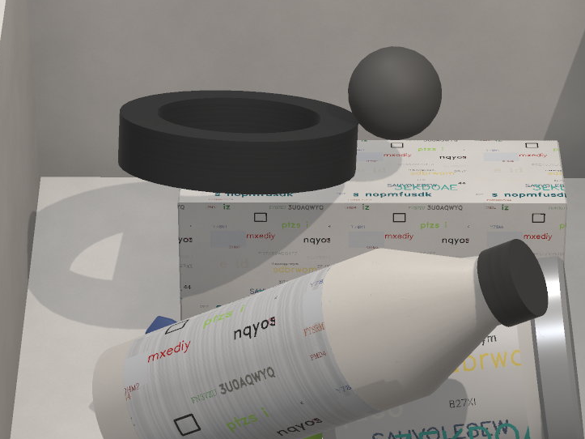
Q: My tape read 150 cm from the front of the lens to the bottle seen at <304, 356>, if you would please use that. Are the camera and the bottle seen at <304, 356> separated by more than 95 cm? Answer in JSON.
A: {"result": true}
